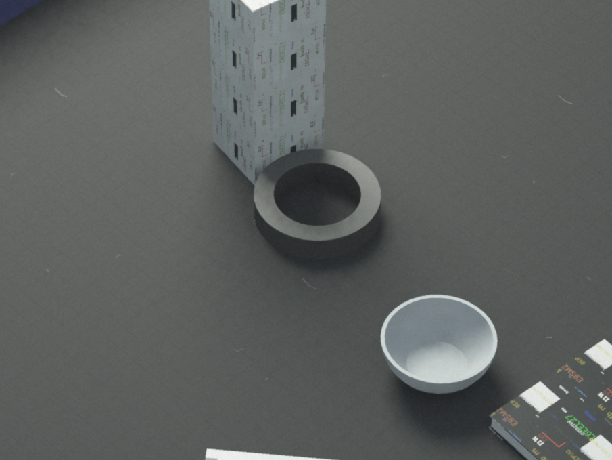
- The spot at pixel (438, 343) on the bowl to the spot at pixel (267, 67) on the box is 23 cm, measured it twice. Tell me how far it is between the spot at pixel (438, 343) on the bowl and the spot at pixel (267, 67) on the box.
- 23 cm
